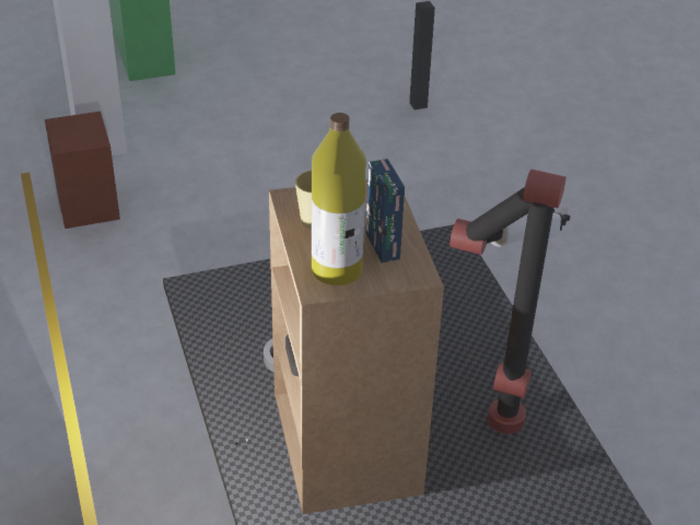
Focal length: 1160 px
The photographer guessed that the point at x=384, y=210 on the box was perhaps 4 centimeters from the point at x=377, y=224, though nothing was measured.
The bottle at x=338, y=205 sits 188 centimeters from the camera.
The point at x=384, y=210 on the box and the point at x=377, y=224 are 6 centimeters apart.
